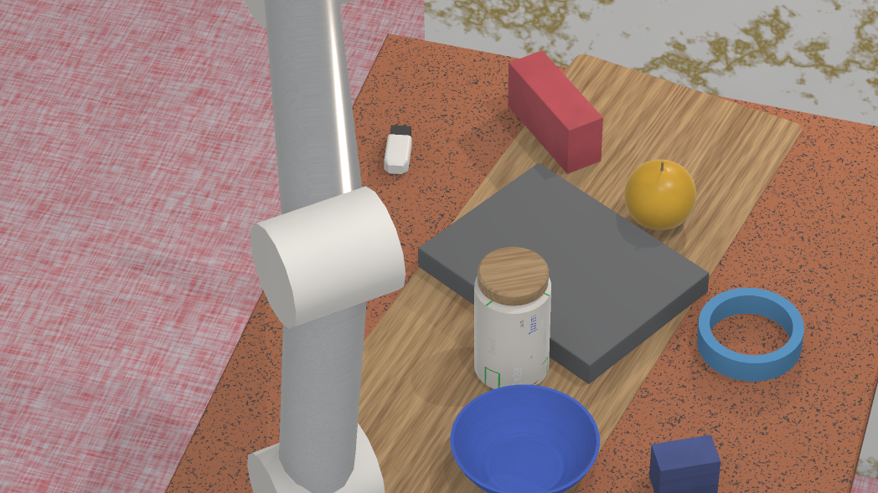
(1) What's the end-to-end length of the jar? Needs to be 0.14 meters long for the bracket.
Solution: 0.13 meters
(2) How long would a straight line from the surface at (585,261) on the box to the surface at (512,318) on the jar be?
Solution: 0.18 meters
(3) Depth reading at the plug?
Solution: 2.62 meters
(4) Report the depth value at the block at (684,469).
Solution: 2.31 meters
